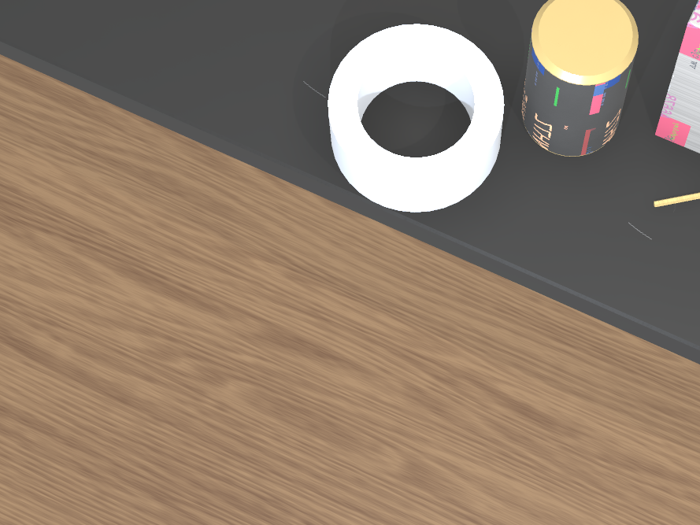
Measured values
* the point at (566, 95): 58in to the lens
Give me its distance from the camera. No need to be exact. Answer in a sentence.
It's 58in away.
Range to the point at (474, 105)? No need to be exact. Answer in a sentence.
The camera is 61in from the point at (474, 105).
